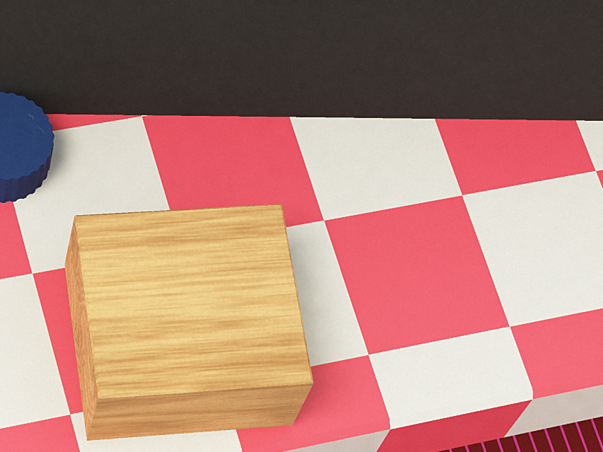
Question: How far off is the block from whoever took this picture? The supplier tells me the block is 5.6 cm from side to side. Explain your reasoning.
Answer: Physical size = 5.6 cm, as given
Edge pixels: (73, 328), (300, 311)
Size in pixels = √((300 − 73)² + (328 − 311)²) = 228 px
Focal length ≈ 2070 px
Distance = focal length × physical size / size in pixels = 2070 × 5.6 / 228 = 50.8 cm
